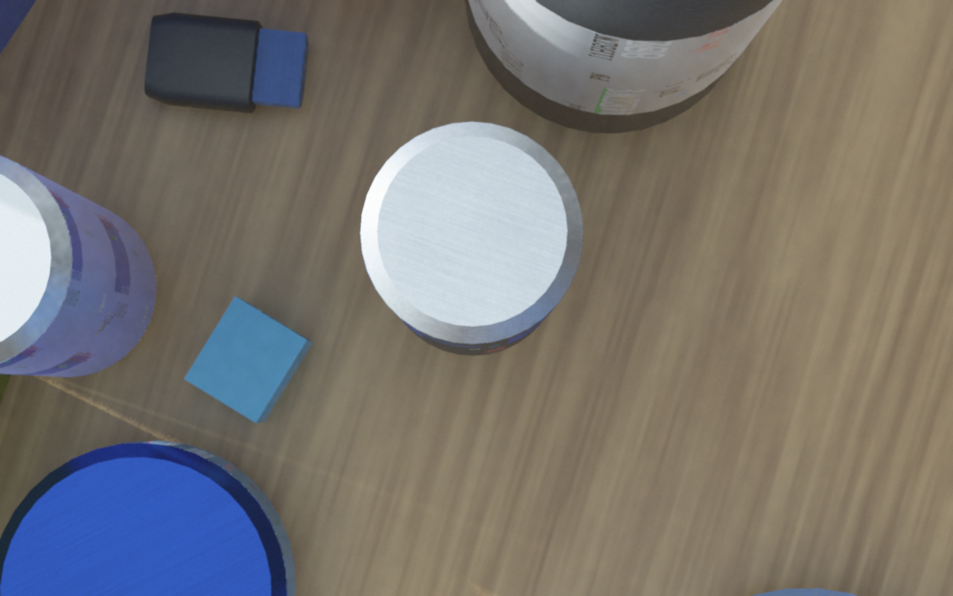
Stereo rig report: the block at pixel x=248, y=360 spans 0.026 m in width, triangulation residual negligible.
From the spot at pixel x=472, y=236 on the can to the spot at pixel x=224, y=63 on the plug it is 0.15 m.
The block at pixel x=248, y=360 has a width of 0.026 m.
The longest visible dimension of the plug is 0.047 m.
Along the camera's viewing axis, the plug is 0.579 m out.
